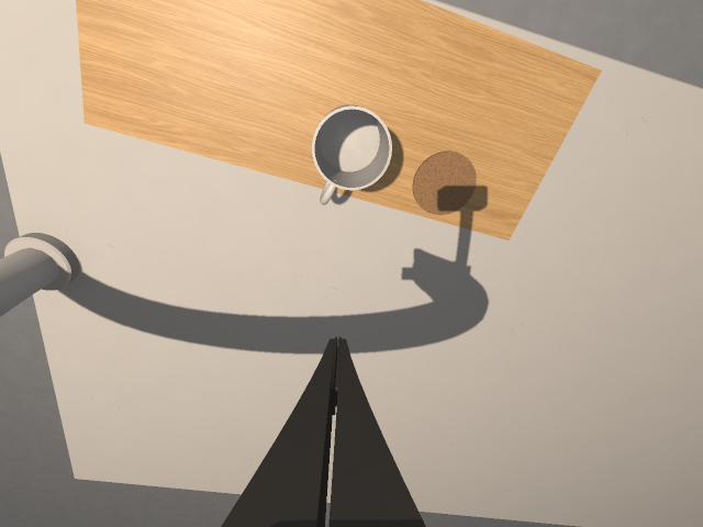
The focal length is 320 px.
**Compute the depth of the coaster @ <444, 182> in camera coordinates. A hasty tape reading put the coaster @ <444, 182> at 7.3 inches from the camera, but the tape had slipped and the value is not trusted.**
Approximately 18.2 inches

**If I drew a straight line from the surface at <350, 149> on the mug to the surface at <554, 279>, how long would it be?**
Approximately 16 inches

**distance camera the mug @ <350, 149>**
Approximately 17.2 inches

